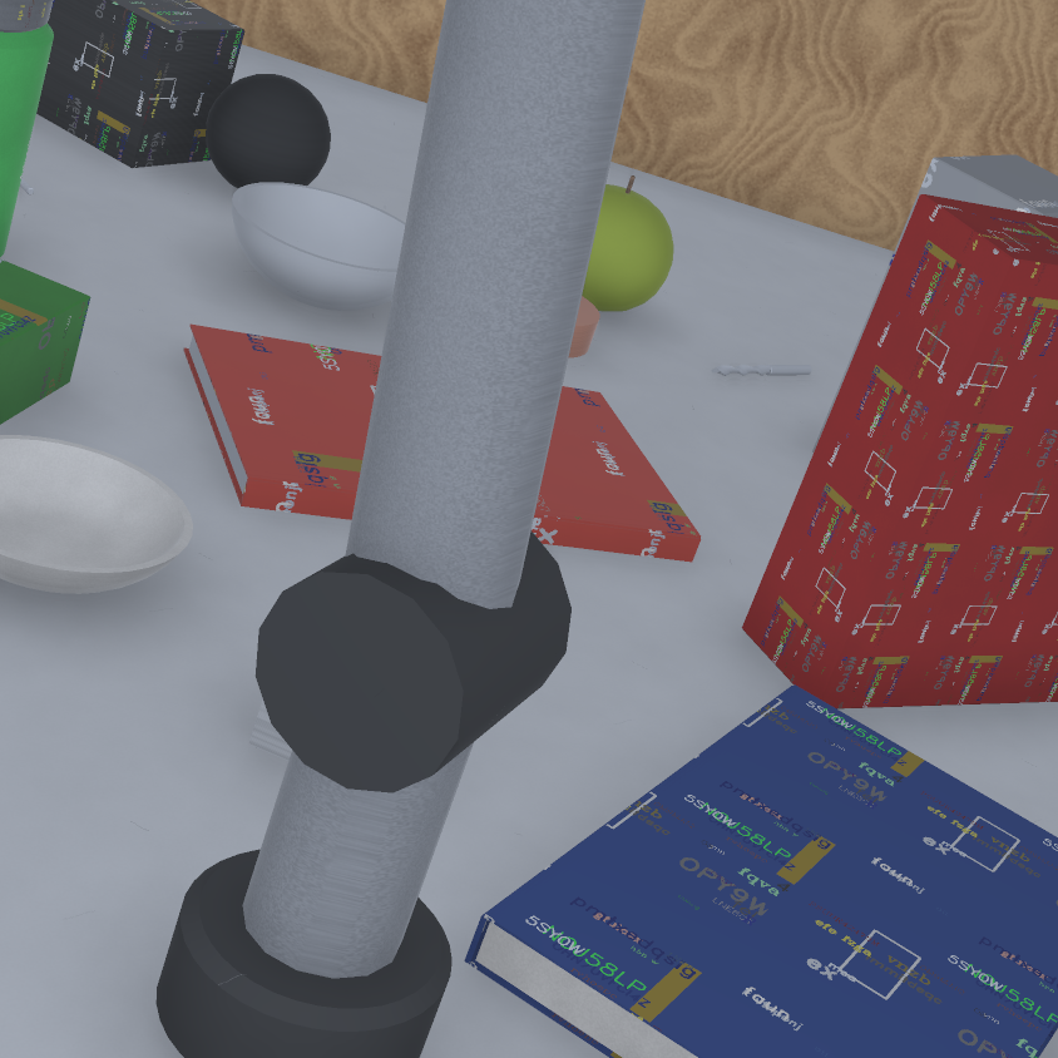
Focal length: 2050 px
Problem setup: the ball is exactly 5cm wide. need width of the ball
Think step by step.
Physical size = 5.0 cm (your figure)
So the width is 5.0 cm.
